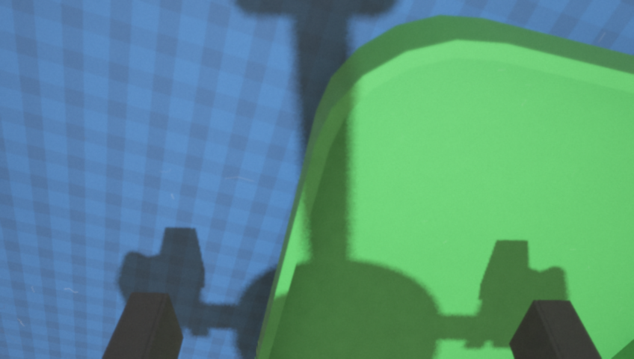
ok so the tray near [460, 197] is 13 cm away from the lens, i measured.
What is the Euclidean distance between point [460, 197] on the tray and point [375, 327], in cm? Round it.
7
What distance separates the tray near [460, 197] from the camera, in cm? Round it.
13
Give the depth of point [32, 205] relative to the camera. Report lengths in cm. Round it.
14
